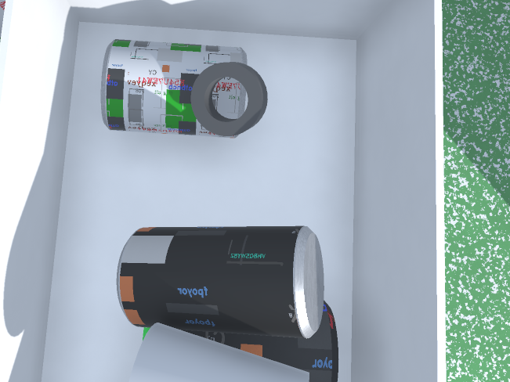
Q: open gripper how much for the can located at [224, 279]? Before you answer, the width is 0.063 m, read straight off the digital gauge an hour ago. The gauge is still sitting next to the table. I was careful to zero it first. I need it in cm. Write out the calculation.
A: Actual span: about 6.3 cm (given)
Answer: 6.3 cm
